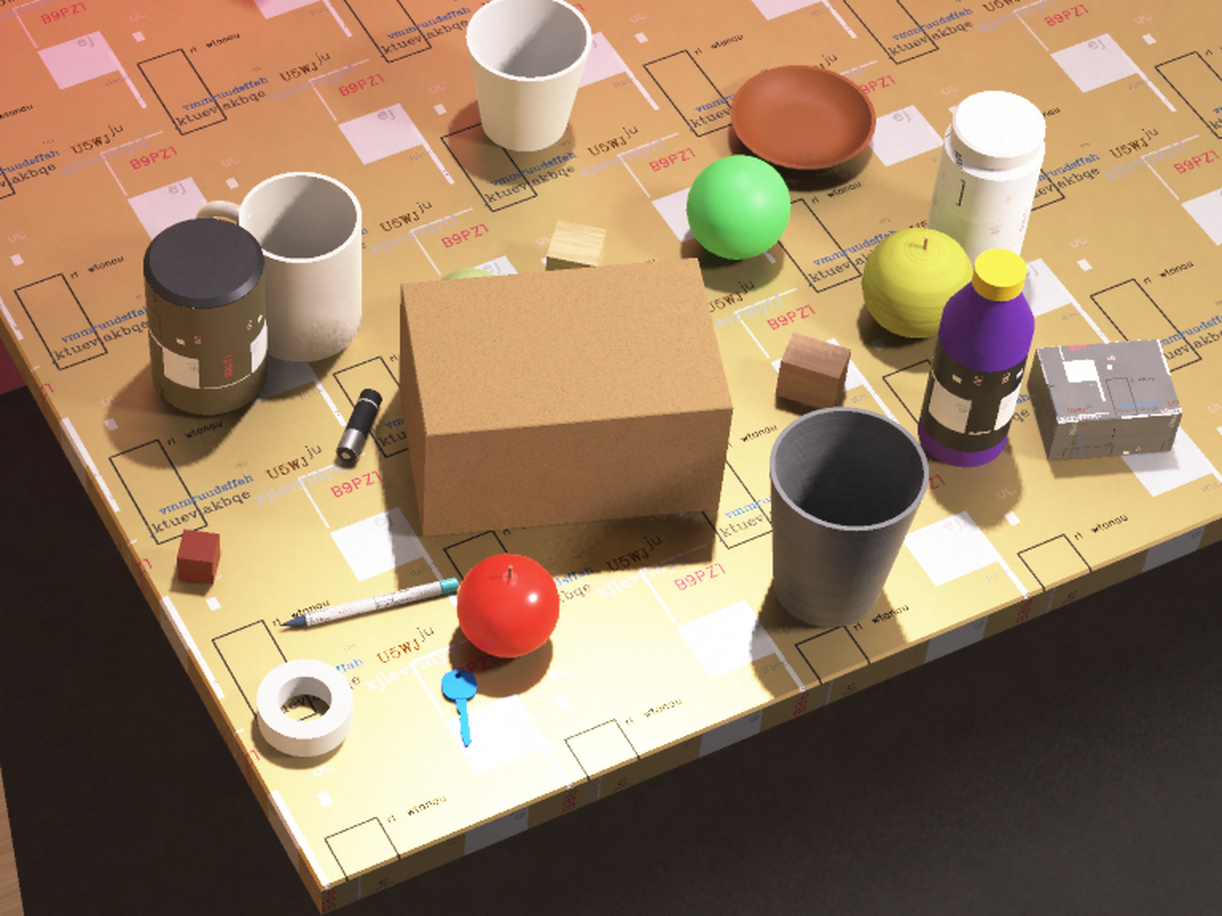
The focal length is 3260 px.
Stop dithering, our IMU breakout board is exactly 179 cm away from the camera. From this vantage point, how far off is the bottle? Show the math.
Physical span ~ 5.3 cm
Edges: (936, 347), (1024, 367)
Apparent span = sqrt((1024 - 936)**2 + (367 - 347)**2) = 90 px
Depth = focal length * physical span / apparent span = 3260 * 5.3 / 90 = 192.0 cm
